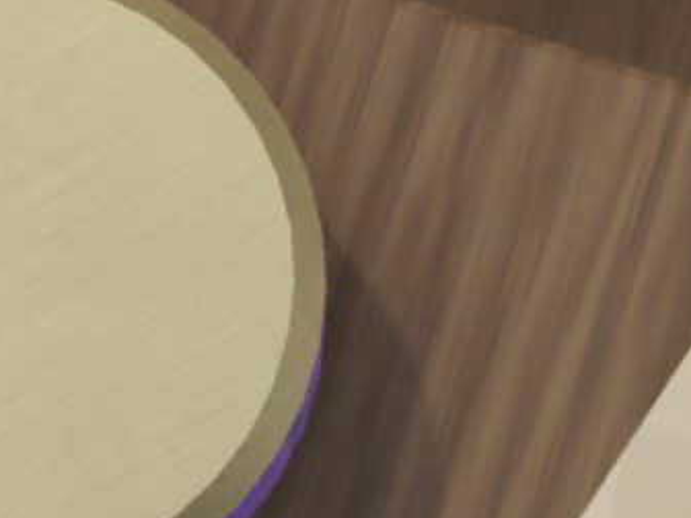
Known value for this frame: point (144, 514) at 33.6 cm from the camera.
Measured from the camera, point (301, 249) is 34.2 cm away.
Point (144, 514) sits 33.6 cm from the camera.
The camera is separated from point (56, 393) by 33.8 cm.
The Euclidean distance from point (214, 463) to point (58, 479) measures 1.5 cm.
